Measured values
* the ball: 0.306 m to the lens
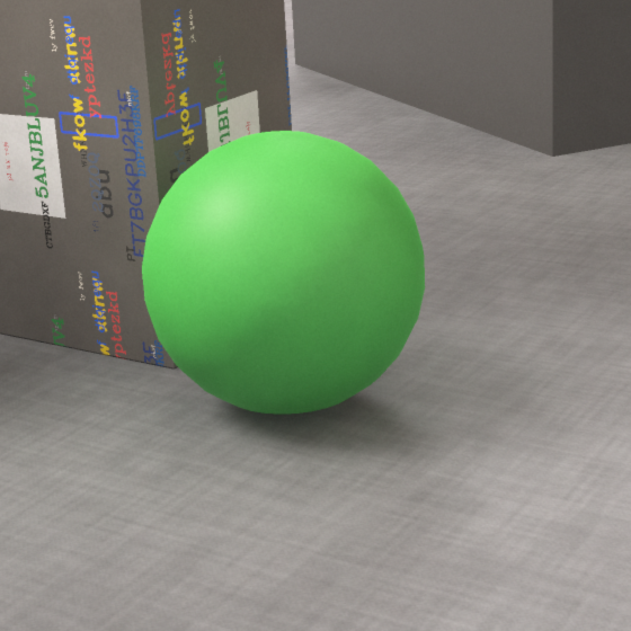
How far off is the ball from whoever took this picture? The ball has a depth from the camera of 0.306 m.
